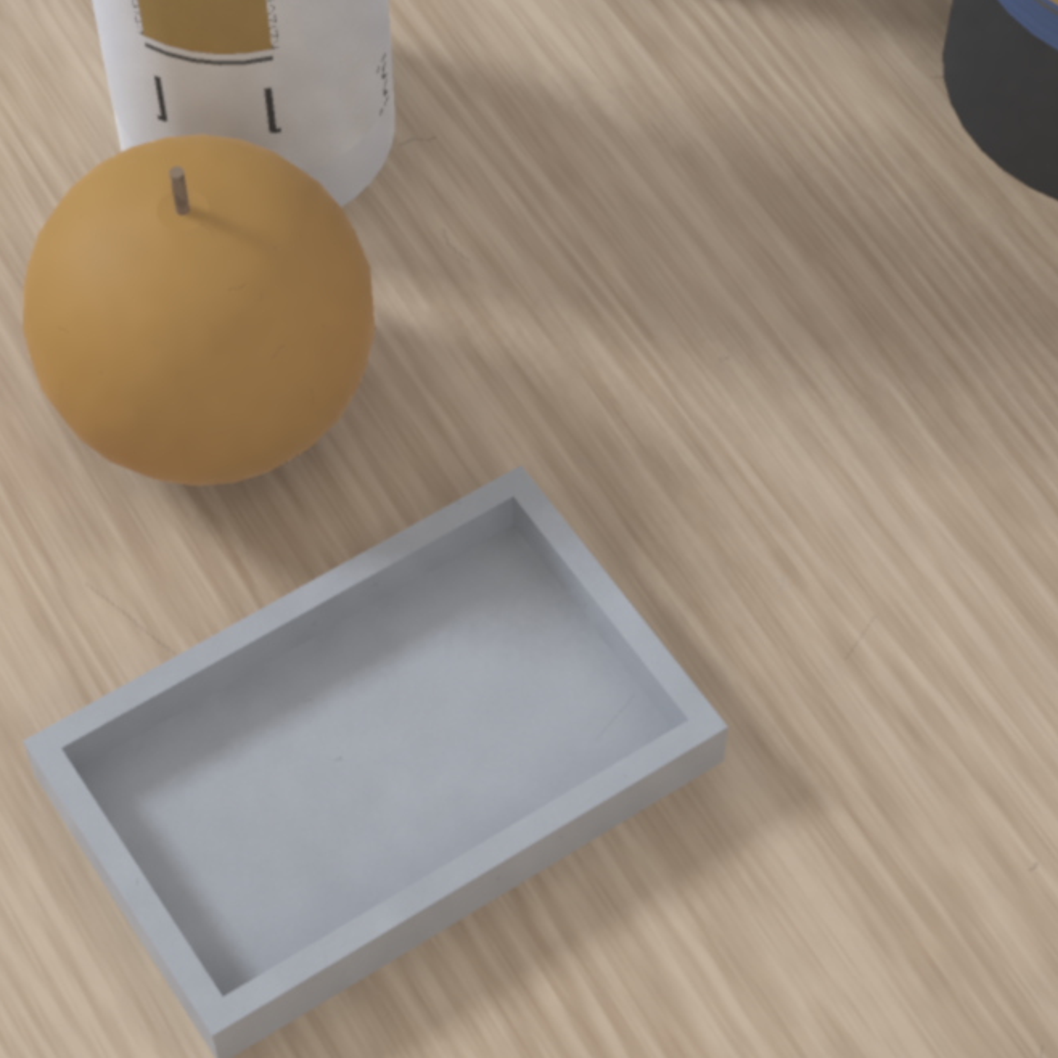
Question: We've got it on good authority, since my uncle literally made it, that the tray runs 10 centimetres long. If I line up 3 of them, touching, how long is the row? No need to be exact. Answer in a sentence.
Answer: That would be 30 centimetres.

